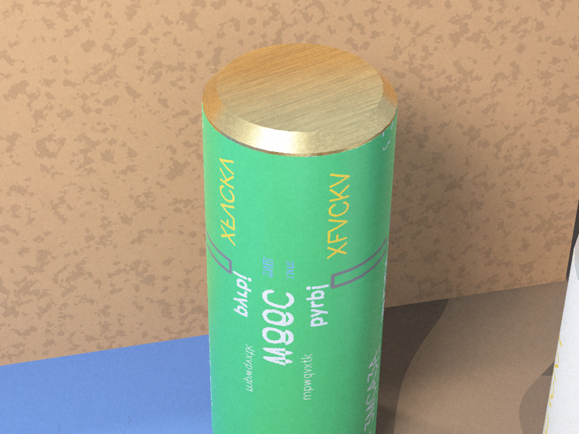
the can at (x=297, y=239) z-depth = 38cm
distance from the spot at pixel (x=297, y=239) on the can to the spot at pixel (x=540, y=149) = 13.9cm
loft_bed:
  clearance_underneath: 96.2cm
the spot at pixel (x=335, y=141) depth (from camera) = 36.5cm
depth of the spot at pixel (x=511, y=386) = 48.3cm
